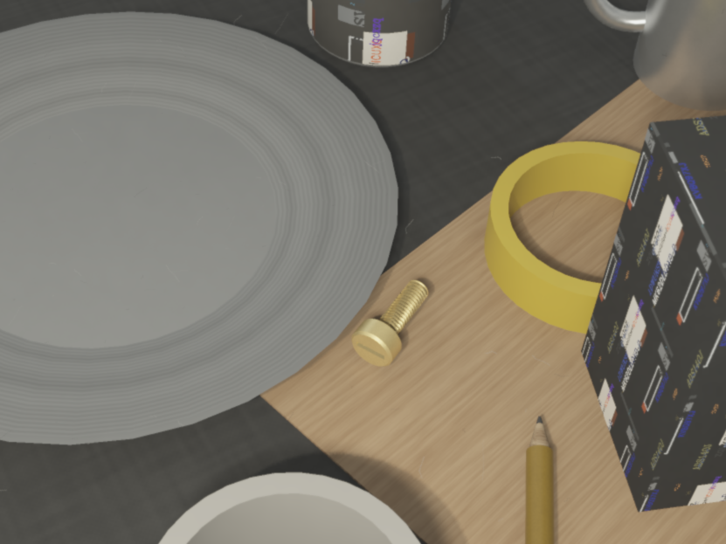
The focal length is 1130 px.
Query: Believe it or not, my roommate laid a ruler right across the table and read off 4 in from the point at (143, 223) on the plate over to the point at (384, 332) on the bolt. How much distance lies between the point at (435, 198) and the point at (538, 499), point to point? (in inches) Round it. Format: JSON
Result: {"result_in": 5}
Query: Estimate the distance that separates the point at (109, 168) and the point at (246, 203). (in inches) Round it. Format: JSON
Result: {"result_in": 2}
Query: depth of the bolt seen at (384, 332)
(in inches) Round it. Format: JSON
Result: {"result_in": 14}
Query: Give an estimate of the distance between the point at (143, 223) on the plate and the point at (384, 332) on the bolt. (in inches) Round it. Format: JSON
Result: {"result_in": 4}
